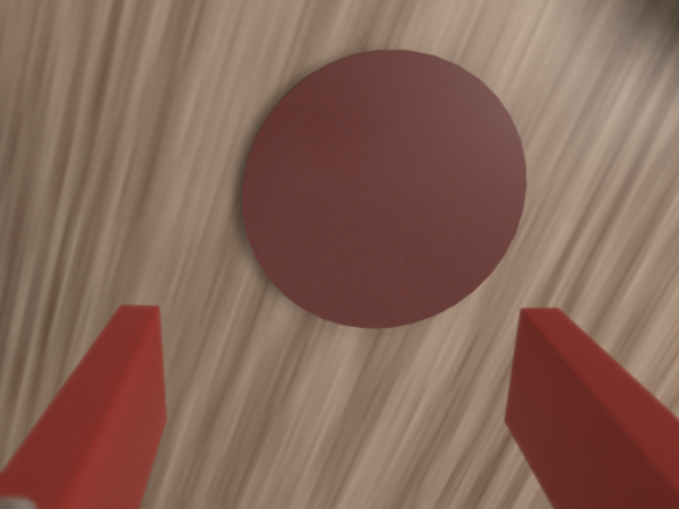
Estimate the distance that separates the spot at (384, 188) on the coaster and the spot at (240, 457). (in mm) 126 millimetres
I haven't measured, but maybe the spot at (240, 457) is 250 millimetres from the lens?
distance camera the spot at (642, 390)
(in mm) 90 millimetres
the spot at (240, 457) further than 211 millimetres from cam Yes
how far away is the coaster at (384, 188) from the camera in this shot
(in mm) 223 millimetres
